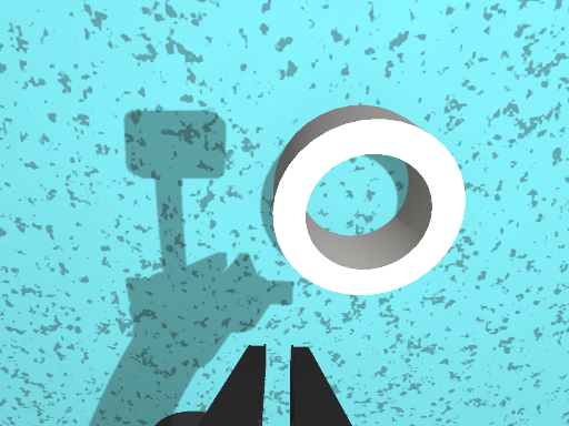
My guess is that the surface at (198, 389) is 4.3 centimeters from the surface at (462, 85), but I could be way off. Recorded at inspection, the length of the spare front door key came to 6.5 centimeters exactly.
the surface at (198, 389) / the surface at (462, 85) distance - 32.3 centimeters
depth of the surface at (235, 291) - 32.3 centimeters
